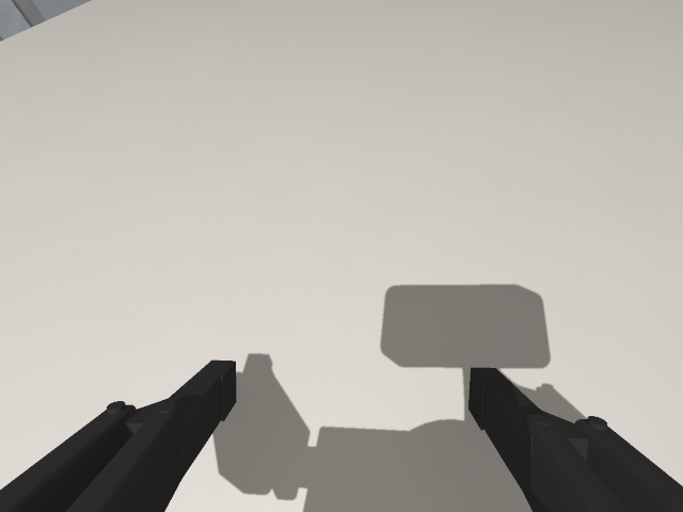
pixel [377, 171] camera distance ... 0.236 m
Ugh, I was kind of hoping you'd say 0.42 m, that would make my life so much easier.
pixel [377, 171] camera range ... 0.236 m
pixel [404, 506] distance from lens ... 0.134 m
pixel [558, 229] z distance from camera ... 0.198 m
